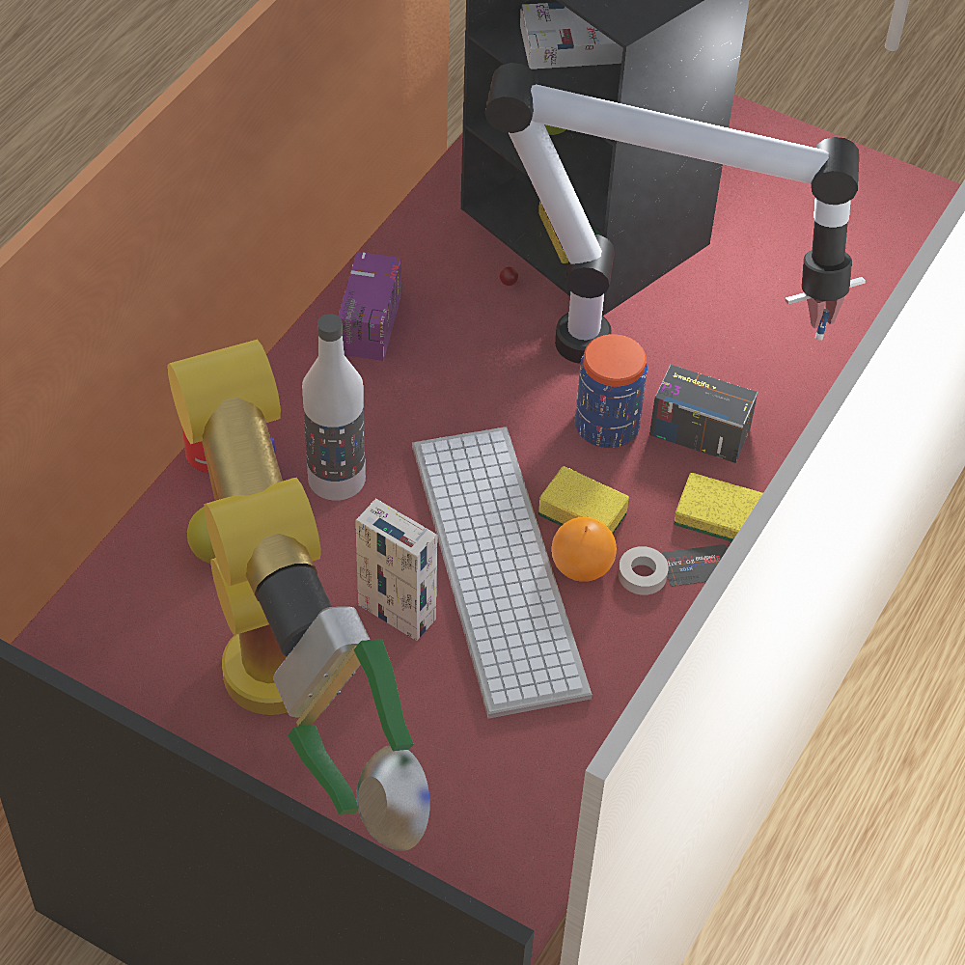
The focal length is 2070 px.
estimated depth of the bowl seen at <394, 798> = 2 m
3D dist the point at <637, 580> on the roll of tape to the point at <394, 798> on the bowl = 0.7 m
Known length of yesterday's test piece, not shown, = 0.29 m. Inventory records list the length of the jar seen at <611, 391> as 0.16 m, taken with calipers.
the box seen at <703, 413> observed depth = 2.8 m
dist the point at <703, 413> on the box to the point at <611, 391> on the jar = 0.14 m
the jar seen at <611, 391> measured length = 0.16 m
